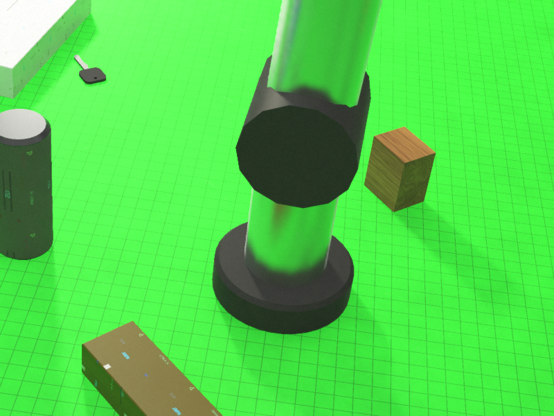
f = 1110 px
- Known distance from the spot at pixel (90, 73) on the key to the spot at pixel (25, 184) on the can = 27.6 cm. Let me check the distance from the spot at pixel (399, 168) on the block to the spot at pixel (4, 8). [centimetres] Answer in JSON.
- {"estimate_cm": 42}
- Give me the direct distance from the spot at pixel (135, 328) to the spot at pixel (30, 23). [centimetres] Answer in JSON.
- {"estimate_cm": 40.6}
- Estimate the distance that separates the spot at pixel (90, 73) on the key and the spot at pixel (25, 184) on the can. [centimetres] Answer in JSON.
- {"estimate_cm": 27.6}
